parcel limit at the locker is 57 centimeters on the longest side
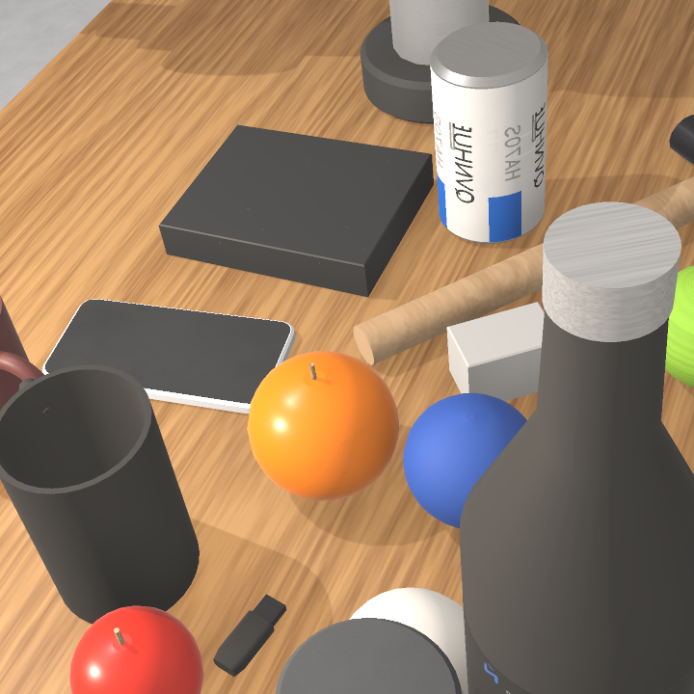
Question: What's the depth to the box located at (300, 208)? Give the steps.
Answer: Real size ≈ 15.0 cm
Edges: (193, 181), (408, 227)
Apparent size = √((408 - 193)² + (227 - 181)²) = 220 px
Focal length ≈ 1130 px
Distance from the camera = focal length · real size / apparent size = 1130 · 15.0 / 220 = 77.0 cm
